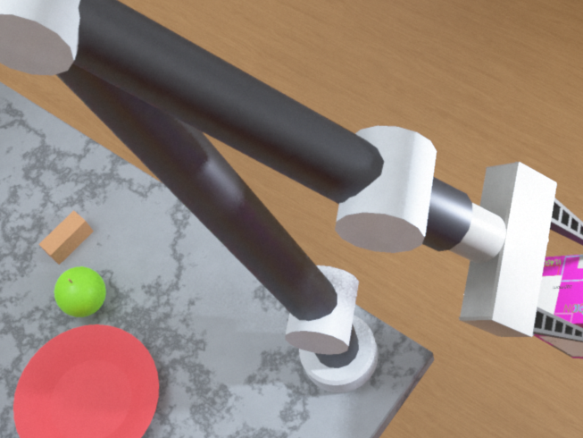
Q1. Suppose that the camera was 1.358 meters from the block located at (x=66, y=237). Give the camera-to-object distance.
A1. 1.358 meters

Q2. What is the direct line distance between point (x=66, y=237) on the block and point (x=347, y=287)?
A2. 0.428 meters

